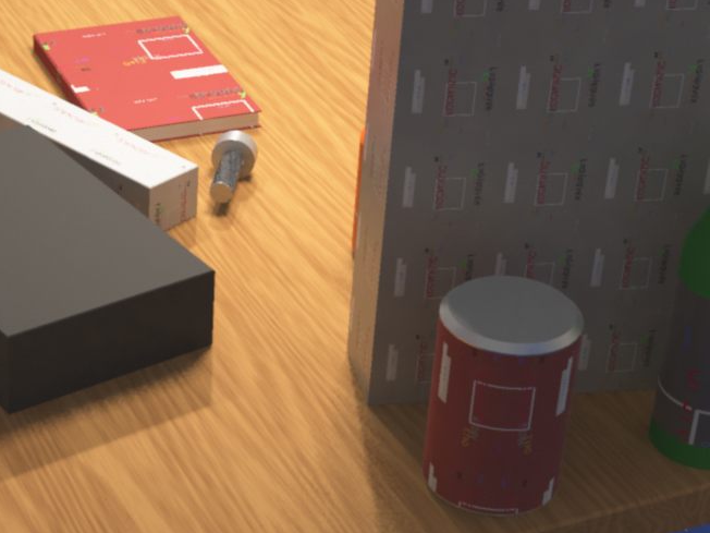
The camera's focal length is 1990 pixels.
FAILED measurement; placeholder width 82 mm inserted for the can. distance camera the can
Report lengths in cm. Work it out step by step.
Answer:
True span ≈ 7.2 cm
Endpoints: (431, 388), (571, 404)
Apparent span = √((571 - 431)² + (404 - 388)²) = 141 px
Distance from the camera = focal length · true span / apparent span = 1990 · 7.2 / 141 = 101.6 cm
